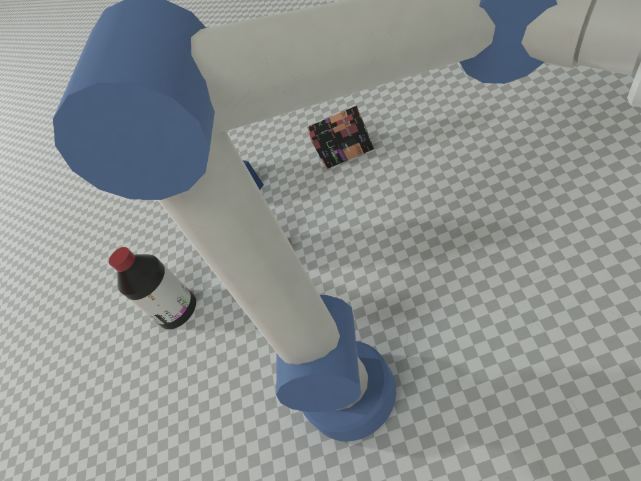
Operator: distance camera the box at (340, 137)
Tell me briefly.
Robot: The scene depth at the box at (340, 137) is 82.5 cm.
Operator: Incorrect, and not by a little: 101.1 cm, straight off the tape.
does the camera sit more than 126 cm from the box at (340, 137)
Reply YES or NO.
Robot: NO
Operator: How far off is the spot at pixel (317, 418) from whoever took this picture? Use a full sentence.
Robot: The distance between the lens and the spot at pixel (317, 418) is 70.8 cm.
